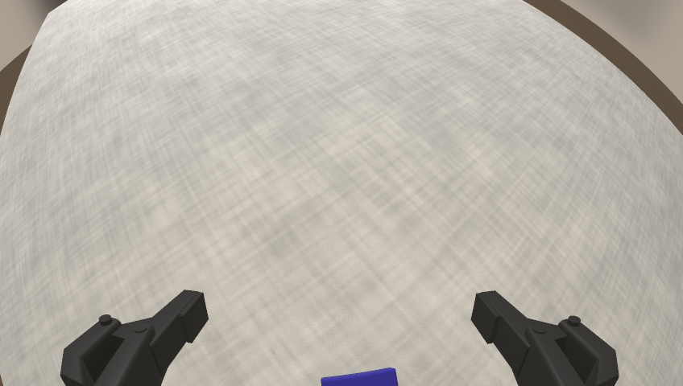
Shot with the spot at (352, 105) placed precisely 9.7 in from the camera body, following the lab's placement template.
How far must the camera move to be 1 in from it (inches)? 8.7 in
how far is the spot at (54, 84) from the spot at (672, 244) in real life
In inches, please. 33.7 in
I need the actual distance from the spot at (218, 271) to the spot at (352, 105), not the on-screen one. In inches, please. 6.6 in
